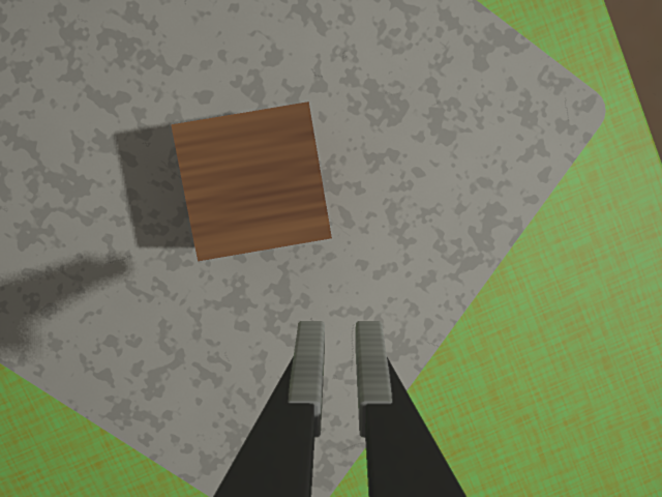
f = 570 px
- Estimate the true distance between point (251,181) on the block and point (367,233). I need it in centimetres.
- 7.3 centimeters.
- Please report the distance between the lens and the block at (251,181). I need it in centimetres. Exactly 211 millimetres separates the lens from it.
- 21.1 centimeters.
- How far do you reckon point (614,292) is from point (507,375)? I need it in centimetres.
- 6.4 centimeters.
